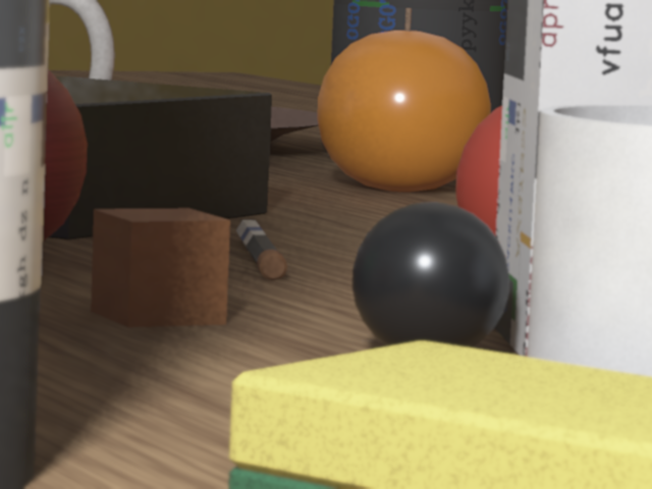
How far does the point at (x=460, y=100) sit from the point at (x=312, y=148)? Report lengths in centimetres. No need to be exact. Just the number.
25
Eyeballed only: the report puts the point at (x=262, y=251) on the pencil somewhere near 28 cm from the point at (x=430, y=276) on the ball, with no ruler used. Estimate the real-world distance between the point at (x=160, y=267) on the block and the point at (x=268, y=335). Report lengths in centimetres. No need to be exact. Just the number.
4
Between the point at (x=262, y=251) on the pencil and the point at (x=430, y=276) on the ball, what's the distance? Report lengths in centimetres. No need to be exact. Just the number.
19
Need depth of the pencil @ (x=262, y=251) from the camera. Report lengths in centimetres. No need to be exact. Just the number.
87
